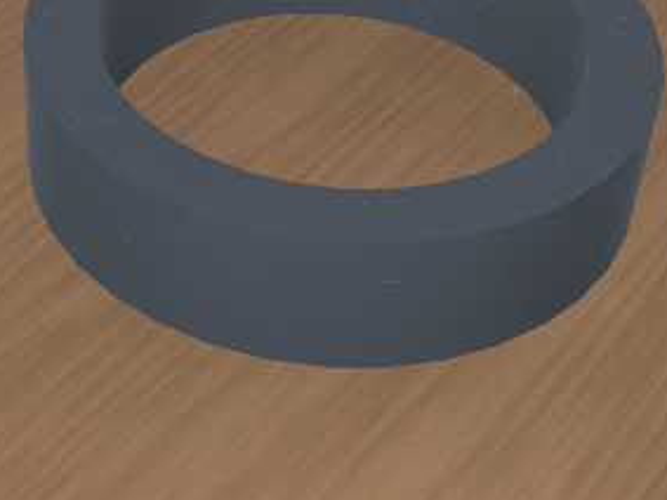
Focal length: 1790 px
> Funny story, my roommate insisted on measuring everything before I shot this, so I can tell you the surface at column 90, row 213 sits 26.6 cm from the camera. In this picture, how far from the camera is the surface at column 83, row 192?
26.5 cm.
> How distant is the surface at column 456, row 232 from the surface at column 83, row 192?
5.6 cm.
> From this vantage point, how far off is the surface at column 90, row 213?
26.6 cm.
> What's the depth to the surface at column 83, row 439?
25.1 cm.
